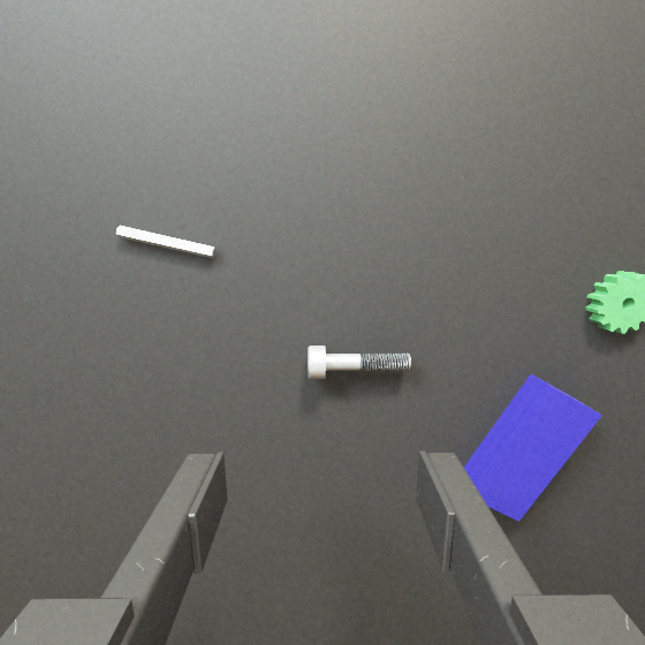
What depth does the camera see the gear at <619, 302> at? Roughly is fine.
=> roughly 0.2 metres
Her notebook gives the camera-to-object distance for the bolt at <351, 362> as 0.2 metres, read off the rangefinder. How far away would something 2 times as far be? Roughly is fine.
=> 0.4 metres
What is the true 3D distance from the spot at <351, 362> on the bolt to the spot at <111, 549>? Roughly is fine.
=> roughly 0.21 metres
